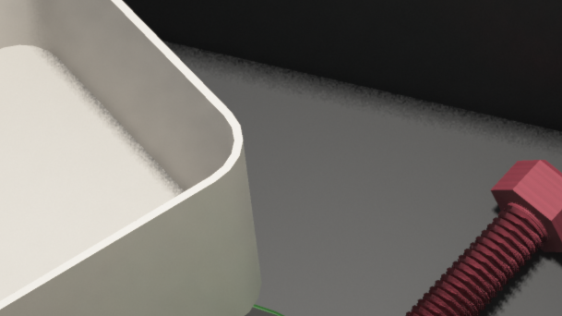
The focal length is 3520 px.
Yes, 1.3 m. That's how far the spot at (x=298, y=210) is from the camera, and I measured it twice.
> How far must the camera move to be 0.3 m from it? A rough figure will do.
1 m
